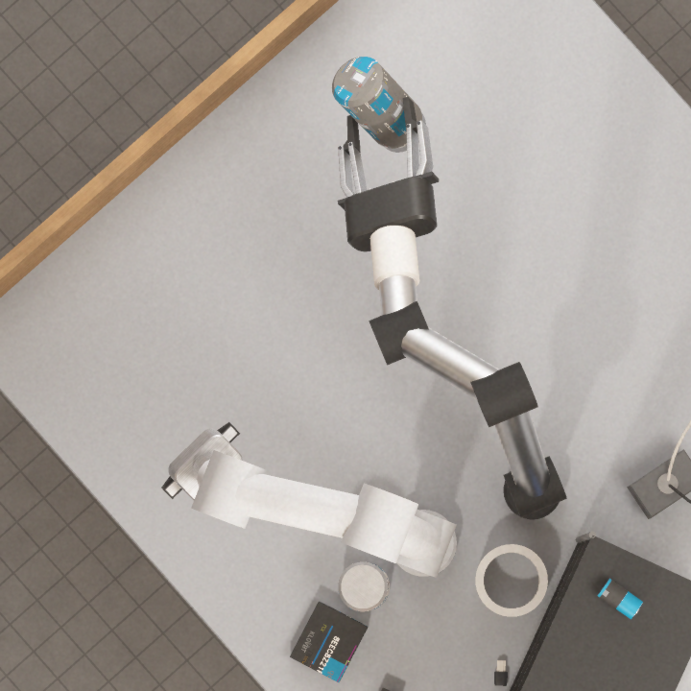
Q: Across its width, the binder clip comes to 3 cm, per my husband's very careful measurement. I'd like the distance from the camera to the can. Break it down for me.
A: True size ≈ 6.8 cm
Endpoints: (338, 586), (389, 586)
Apparent size = 389 - 338 = 51 px
Focal length ≈ 3170 px
Distance = focal length · true size / apparent size = 3170 · 6.8 / 51 = 422.7 cm
